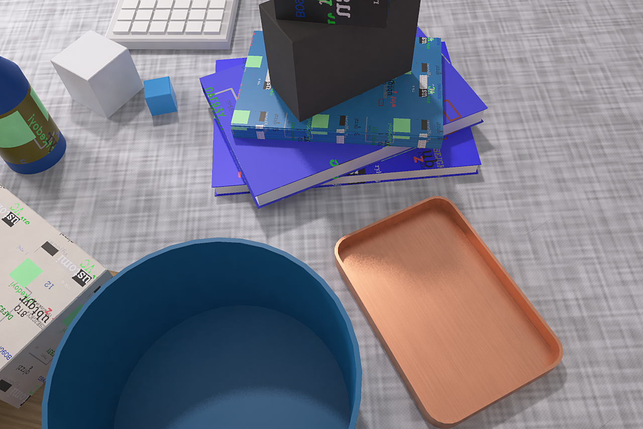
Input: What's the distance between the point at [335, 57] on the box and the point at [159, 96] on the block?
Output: 18.4 cm.
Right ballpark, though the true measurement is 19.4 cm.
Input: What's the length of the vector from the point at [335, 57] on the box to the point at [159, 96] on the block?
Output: 19.4 cm.
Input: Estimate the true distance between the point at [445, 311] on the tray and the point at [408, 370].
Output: 5.7 cm.
